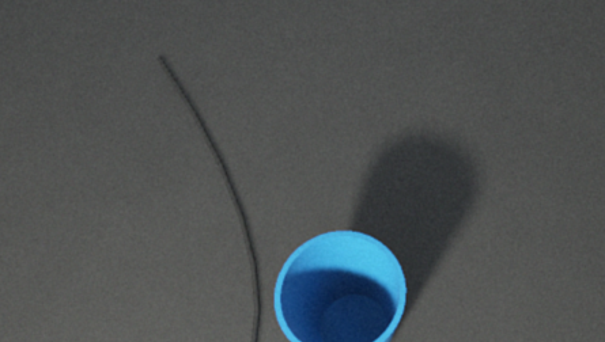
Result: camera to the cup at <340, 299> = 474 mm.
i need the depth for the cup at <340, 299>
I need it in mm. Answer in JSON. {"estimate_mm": 474}
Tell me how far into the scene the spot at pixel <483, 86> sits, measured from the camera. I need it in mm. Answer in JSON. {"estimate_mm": 539}
